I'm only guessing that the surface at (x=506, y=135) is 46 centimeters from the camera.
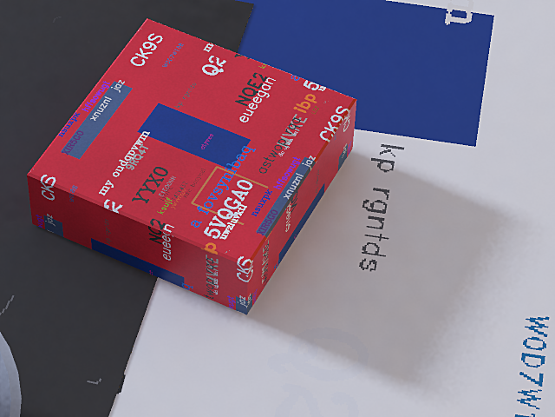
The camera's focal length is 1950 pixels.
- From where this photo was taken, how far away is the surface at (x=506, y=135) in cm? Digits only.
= 69.7
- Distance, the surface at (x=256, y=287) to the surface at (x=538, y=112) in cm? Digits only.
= 13.4
